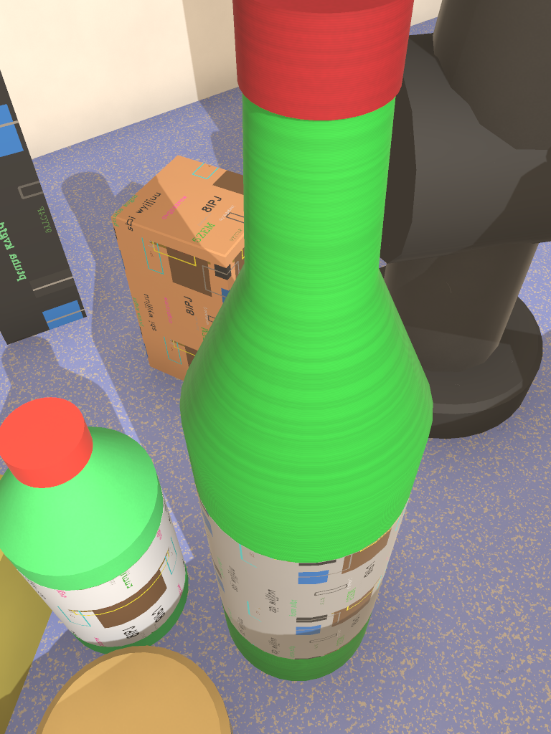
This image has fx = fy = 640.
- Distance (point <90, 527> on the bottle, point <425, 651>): 0.188 m
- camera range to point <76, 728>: 0.271 m
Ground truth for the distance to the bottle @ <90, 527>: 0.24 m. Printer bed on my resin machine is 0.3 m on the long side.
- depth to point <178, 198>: 0.354 m
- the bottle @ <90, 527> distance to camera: 0.24 m
